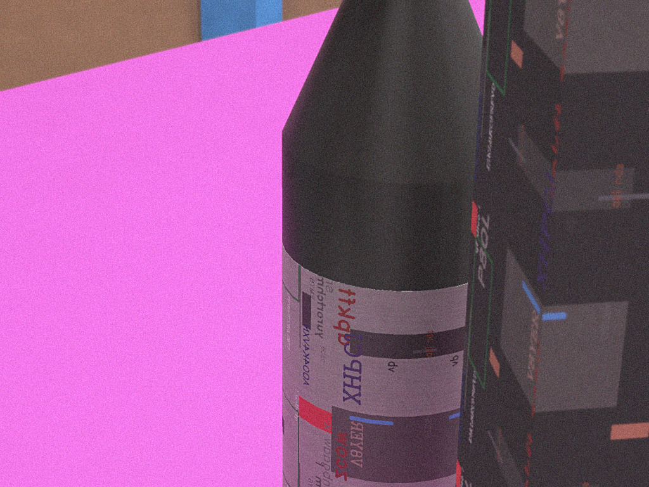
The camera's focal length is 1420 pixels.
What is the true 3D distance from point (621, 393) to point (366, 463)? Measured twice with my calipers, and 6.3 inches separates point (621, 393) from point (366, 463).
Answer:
6.3 inches.
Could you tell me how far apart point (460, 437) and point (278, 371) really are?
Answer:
11.3 inches.
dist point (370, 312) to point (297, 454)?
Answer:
2.3 inches.
